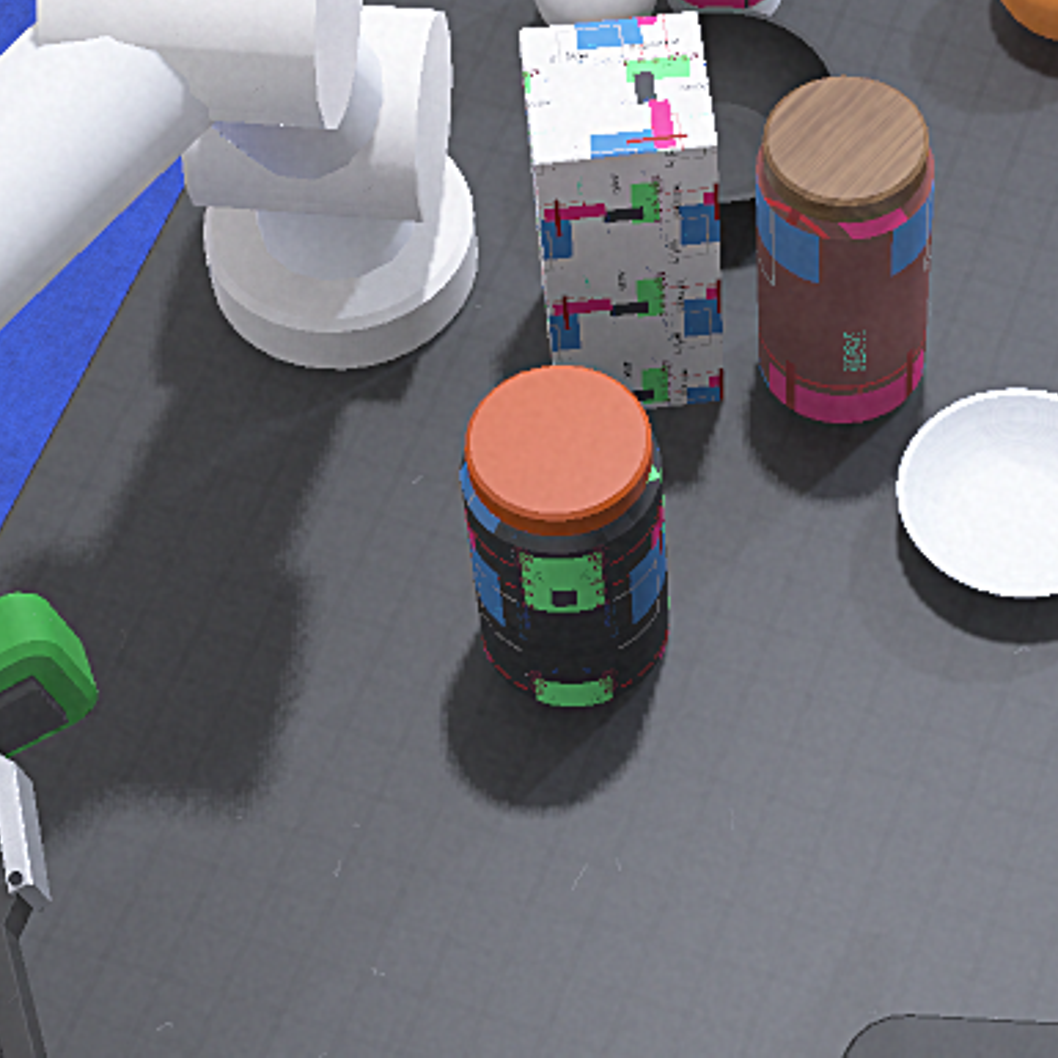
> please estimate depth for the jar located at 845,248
It's about 1.44 metres away.
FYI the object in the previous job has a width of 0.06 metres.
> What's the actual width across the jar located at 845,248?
Something like 0.07 metres.
